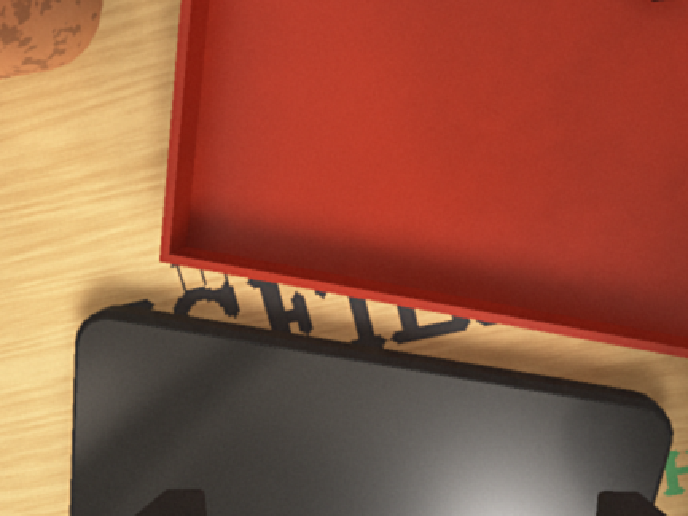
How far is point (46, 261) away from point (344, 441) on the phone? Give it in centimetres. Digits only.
9.1
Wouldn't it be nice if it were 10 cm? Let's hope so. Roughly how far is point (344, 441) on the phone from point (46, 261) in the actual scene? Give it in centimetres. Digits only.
9.1
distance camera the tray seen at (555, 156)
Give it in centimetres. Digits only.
12.9
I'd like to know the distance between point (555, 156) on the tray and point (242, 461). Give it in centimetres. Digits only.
11
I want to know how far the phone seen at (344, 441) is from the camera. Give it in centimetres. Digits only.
14.5
